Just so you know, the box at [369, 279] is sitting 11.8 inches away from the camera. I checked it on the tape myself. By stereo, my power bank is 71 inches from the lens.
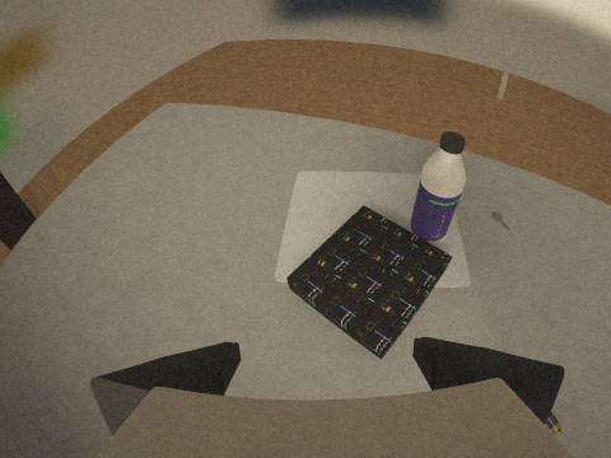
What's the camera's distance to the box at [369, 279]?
11.8 inches.
